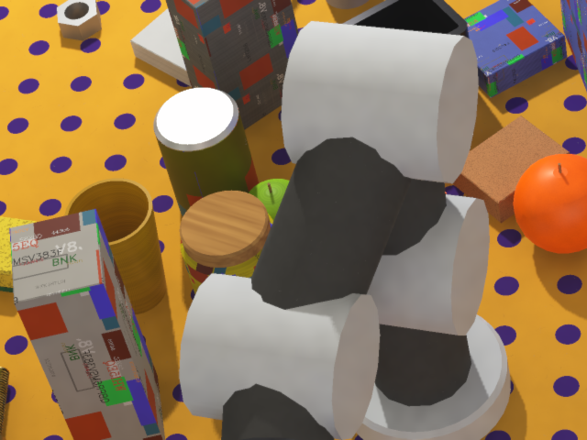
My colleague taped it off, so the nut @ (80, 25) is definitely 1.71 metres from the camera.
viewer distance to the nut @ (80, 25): 1.71 metres.
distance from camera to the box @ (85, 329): 1.33 metres.
